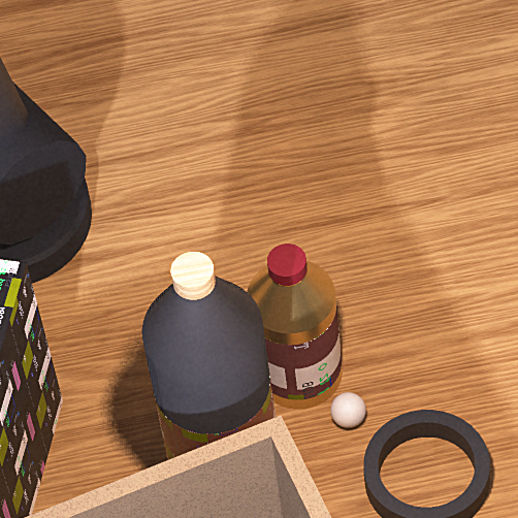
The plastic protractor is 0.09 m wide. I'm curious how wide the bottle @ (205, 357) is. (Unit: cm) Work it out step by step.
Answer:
Distance ≈ 197.5 cm
Endpoints: (148, 362), (264, 338)
Apparent size = √((264 − 148)² + (362 − 338)²) = 118 px
Focal length ≈ 2750 px
Actual size = distance × apparent size ÷ focal length = 197.5 × 118 ÷ 2750 = 8.5 cm
